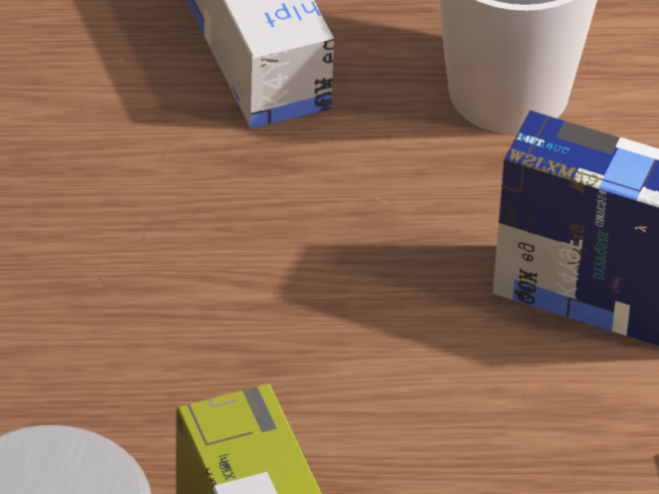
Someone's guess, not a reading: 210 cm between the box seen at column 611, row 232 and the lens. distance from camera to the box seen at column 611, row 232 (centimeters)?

174

